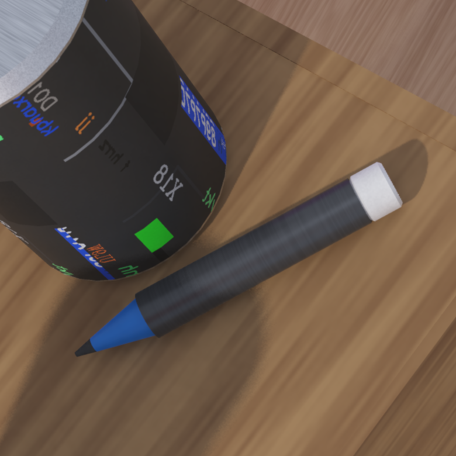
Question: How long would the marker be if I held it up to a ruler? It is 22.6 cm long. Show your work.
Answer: Physical size: about 22.6 cm (from the question)
So the length is 22.6 cm.
